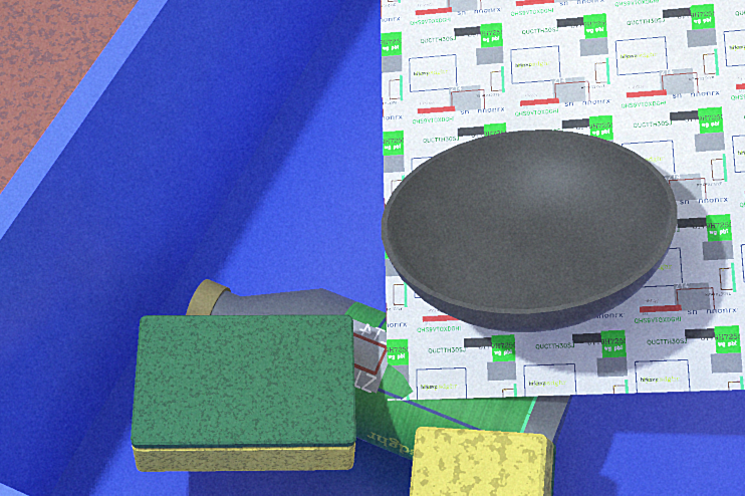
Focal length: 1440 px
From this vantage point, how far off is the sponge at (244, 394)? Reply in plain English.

Maybe 27 inches.

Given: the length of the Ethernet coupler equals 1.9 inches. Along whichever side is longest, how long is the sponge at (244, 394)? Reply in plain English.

About 4 inches, I think.

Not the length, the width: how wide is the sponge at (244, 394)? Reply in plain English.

3 inches wide.

